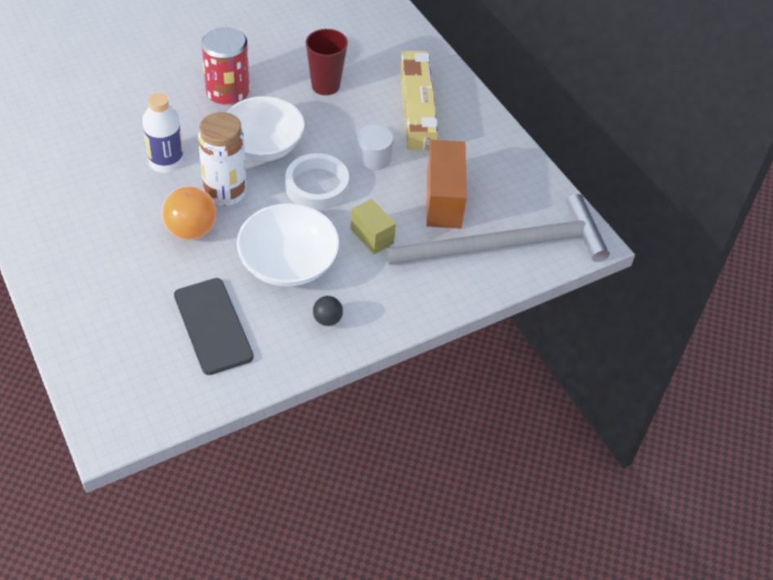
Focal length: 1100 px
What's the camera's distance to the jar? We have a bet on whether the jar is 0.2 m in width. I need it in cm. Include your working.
Real size ≈ 6.3 cm
Edge pixels: (201, 159), (244, 157)
Size in the image = √((244 - 201)² + (159 - 157)²) = 43 px
Depth = focal length · real size / size in the image = 1100 · 6.3 / 43 = 161.2 cm
